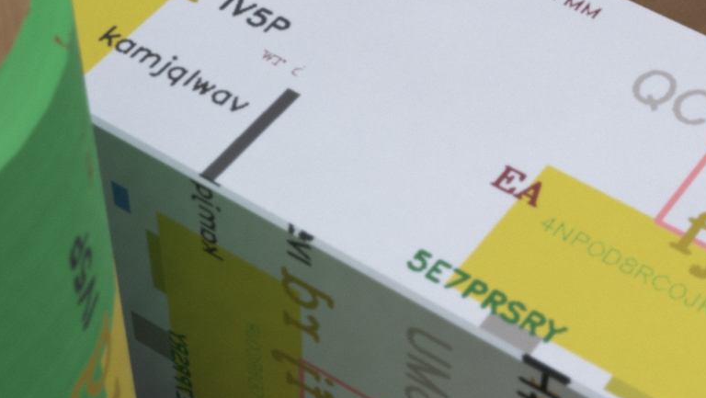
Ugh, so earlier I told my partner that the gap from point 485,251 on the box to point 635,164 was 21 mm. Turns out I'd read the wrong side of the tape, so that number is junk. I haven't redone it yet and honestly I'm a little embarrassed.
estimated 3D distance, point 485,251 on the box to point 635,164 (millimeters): 26
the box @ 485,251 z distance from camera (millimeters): 236
